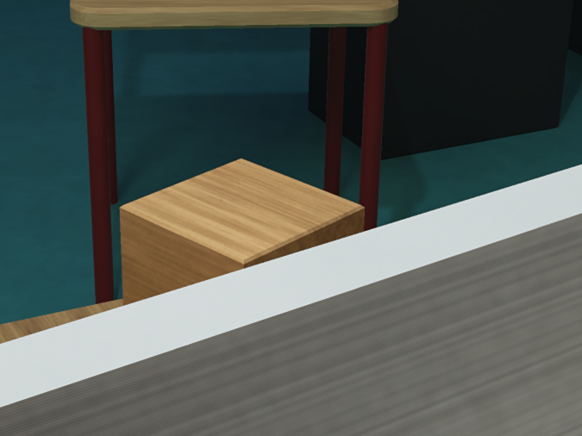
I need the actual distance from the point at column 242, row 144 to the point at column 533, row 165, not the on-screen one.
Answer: 53.5 centimeters.
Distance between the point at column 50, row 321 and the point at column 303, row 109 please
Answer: 245.2 centimeters.
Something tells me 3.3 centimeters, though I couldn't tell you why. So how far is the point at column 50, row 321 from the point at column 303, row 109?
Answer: 245.2 centimeters.
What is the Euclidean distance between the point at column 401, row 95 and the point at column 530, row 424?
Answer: 229.6 centimeters.
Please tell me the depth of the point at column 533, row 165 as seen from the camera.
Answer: 254 centimeters.
